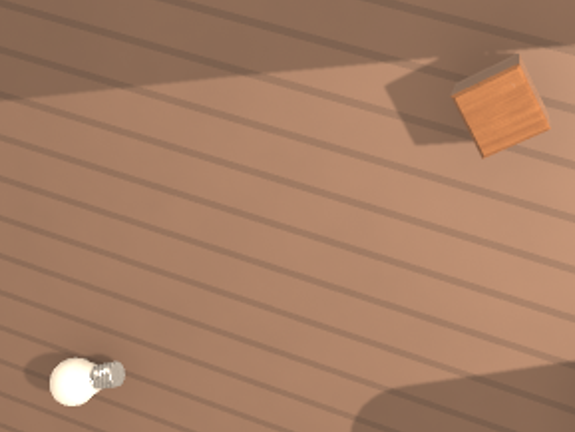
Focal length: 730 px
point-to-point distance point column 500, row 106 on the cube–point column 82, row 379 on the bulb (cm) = 27.4
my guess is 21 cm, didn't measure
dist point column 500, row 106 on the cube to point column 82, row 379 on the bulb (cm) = 27.4
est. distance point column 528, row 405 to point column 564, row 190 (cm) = 11.5
